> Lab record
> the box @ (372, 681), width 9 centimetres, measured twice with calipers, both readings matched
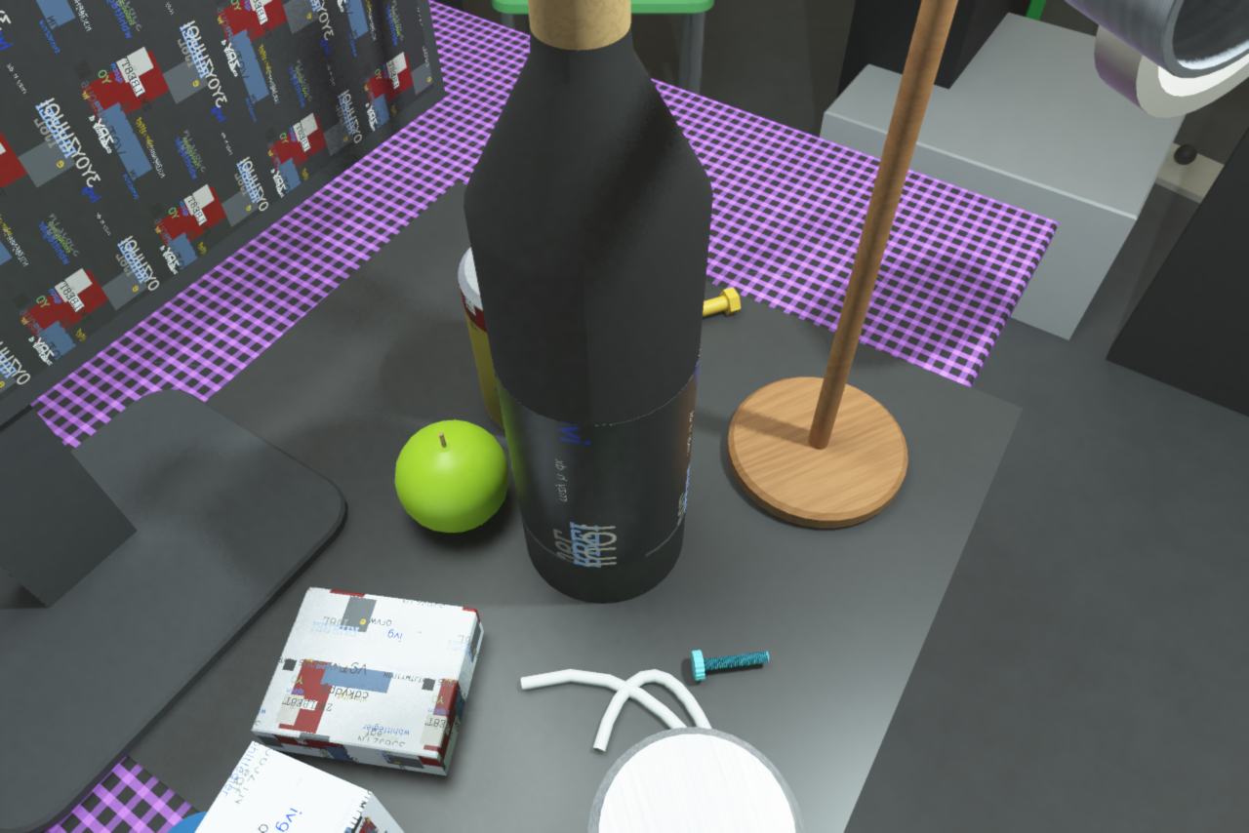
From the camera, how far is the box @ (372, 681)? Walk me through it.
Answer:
Real span ≈ 9.0 cm (given)
Edges: (278, 664), (467, 693)
Span in pixels = sqrt((467 - 278)^2 + (693 - 664)^2) = 191 px
Focal length ≈ 890 px
Distance from the camera = focal length * real span / span in pixels = 890 * 9.0 / 191 = 41.9 cm
